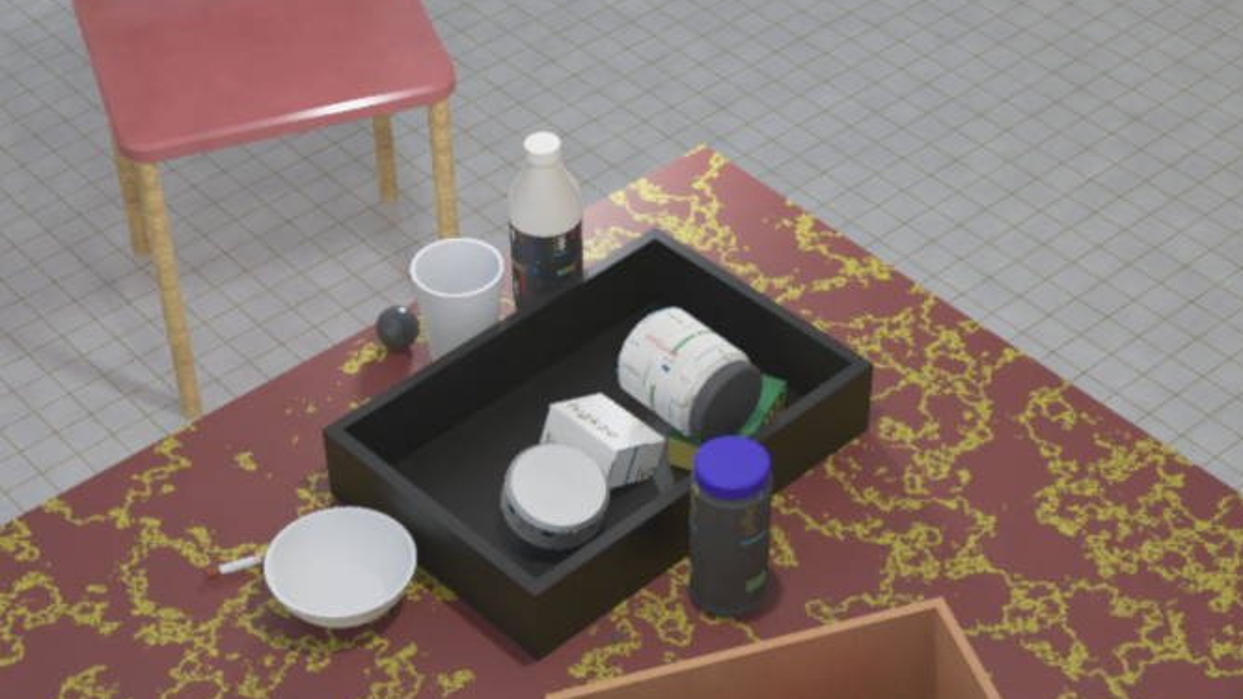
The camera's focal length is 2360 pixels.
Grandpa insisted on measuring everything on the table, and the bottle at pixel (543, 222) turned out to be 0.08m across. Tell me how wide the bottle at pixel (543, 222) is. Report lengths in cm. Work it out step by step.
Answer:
Real size ~ 8.0 cm (from the question)
Answer: 8.0 cm
